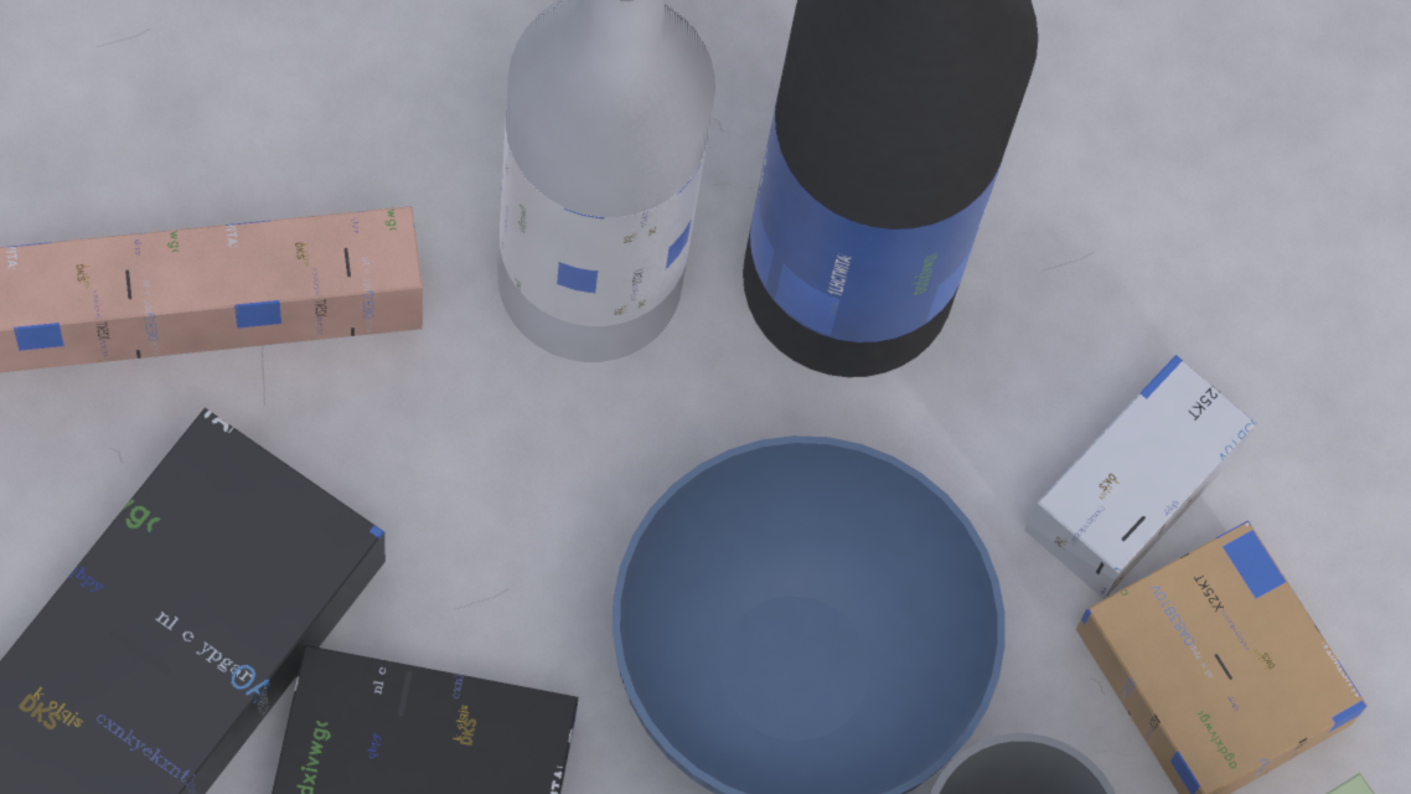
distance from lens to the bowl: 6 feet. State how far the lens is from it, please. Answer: 6 feet
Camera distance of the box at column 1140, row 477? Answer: 6 feet
